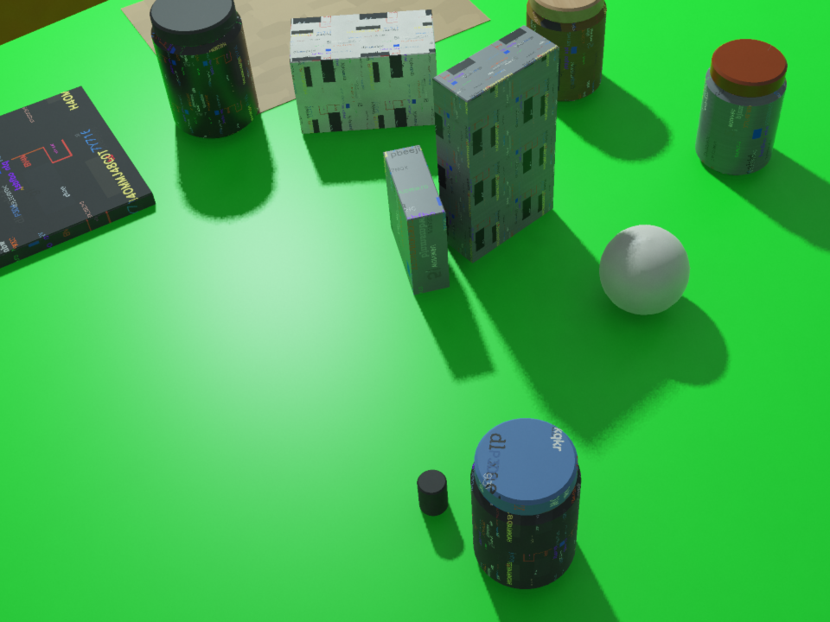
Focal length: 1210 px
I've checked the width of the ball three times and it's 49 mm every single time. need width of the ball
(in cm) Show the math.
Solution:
Actual size = 4.9 cm, as given
There's nothing to calculate: the width is 4.9 cm.
